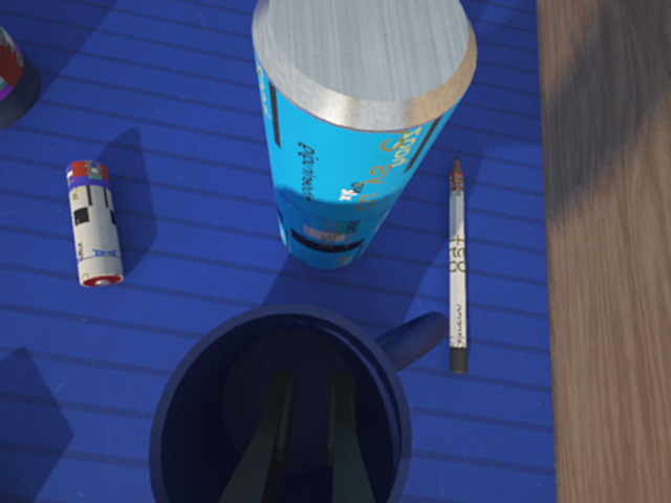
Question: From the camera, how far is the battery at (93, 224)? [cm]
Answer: 17.3 cm

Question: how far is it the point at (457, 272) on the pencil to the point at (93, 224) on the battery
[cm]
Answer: 19.4 cm

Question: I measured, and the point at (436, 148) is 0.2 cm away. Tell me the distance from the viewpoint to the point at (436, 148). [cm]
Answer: About 22.9 cm, going by the photo. Is 0.2 cm a typo?

